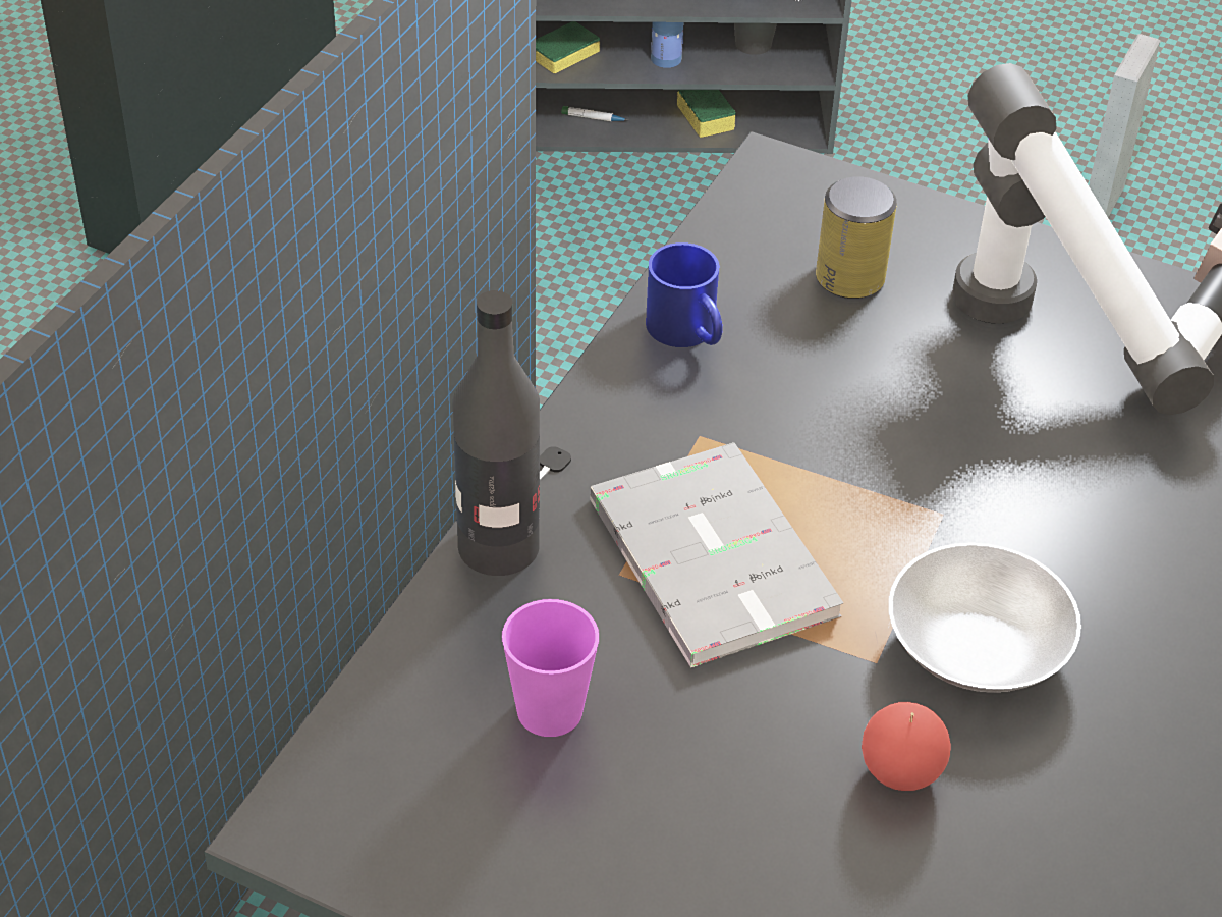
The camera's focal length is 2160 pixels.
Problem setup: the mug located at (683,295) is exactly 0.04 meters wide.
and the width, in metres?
The span of the mug located at (683,295) from edge to edge is 0.04 meters.

